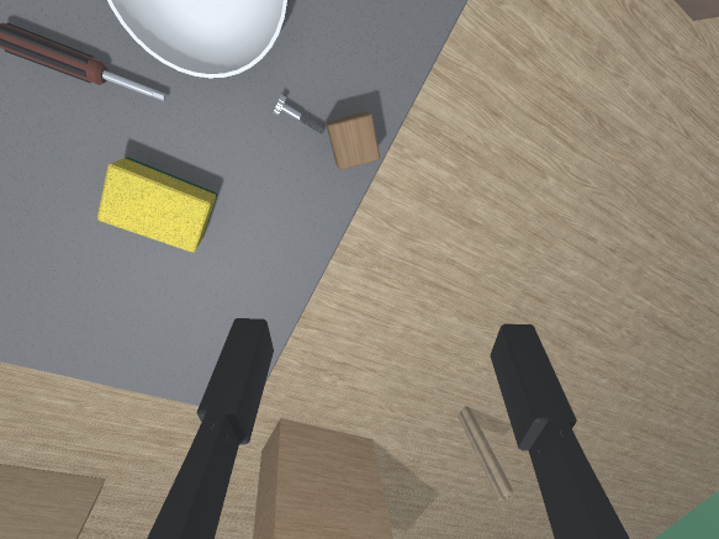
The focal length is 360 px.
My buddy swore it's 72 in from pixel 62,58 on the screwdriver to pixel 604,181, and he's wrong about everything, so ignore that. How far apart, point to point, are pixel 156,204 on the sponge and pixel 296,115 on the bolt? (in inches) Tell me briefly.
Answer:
Pixel 156,204 on the sponge and pixel 296,115 on the bolt are 6.4 in apart.
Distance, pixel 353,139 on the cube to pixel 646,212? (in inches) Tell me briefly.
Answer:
A straight line from pixel 353,139 on the cube to pixel 646,212 would be 71.9 in long.
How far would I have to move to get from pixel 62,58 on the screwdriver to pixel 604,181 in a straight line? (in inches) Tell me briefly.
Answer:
The direct distance between pixel 62,58 on the screwdriver and pixel 604,181 works out to 69.9 in.
